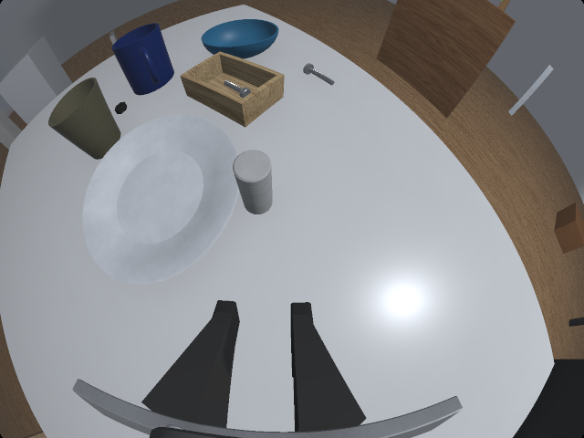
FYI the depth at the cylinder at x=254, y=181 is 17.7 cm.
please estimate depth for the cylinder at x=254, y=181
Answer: 17.7 cm
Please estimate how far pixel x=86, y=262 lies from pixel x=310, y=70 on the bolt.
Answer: 45.2 cm
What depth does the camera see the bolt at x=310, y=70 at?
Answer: 32.9 cm
